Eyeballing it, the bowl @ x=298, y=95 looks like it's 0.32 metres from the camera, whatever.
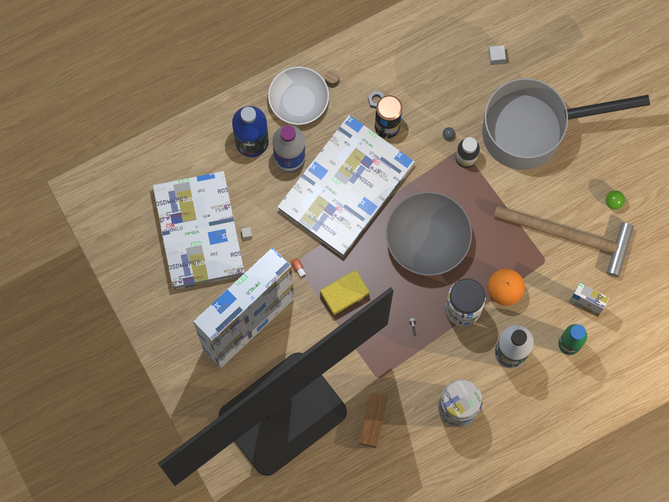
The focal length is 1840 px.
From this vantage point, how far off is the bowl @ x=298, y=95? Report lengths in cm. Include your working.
Actual size ≈ 12.5 cm
Opposite edges: (268, 95), (328, 95)
Apparent size = 328 − 268 = 60 px
Depth = focal length × actual size ÷ apparent size = 1840 × 12.5 ÷ 60 = 383.3 cm
